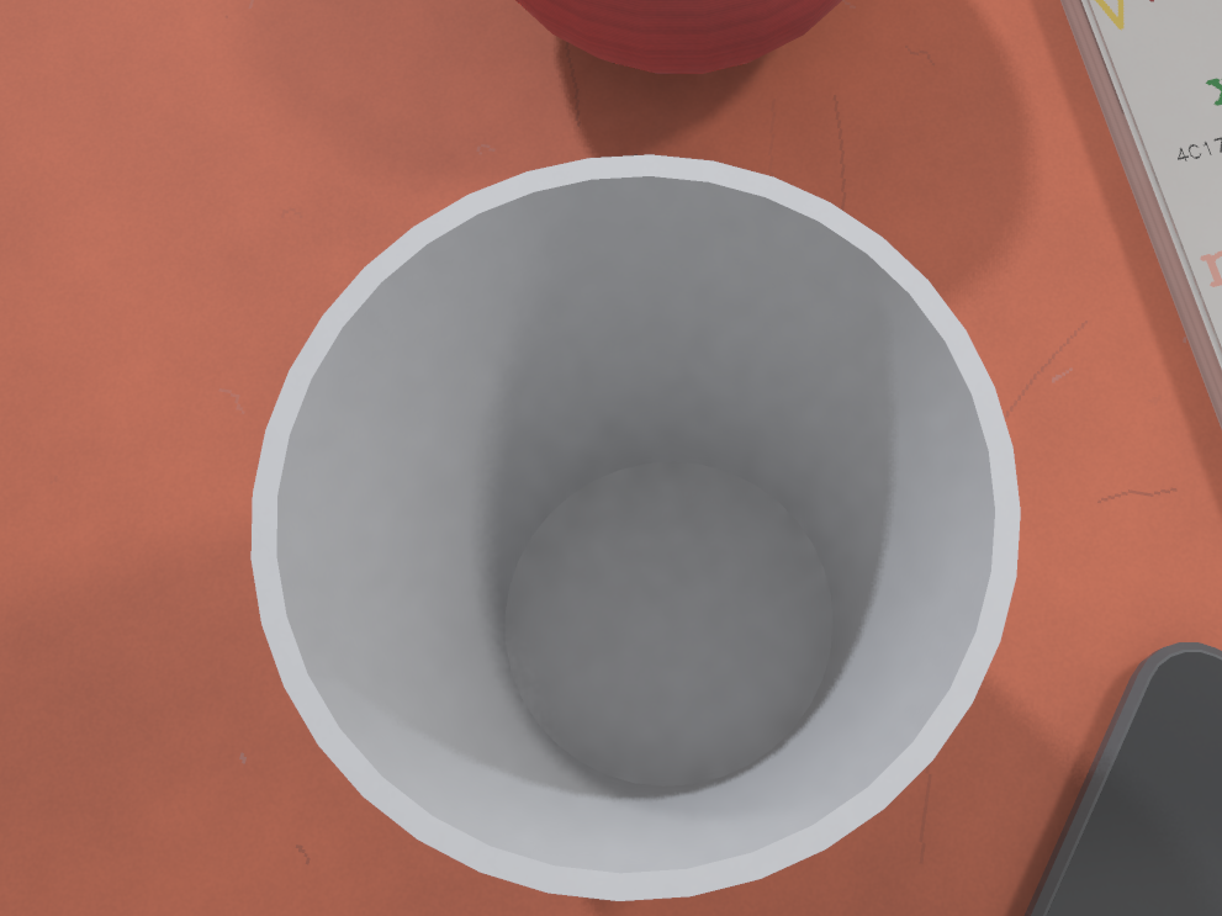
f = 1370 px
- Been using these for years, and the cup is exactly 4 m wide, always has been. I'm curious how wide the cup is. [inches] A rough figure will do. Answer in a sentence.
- Roughly 4 inches. The 4 m figure must have the wrong number or unit.
